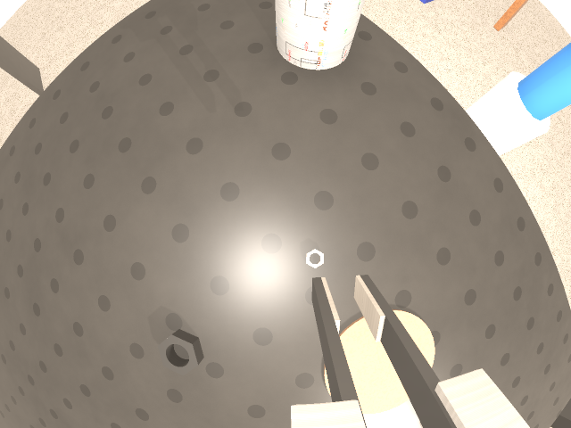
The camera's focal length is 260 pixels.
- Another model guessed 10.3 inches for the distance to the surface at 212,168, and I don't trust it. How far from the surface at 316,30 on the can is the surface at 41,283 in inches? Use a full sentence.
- Measured point to point, the surface at 316,30 on the can and the surface at 41,283 are 14.6 inches apart.
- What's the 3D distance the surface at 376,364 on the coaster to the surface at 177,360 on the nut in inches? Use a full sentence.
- Taking depth into account, the surface at 376,364 on the coaster and the surface at 177,360 on the nut are 6.6 inches apart.
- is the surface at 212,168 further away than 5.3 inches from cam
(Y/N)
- Y.
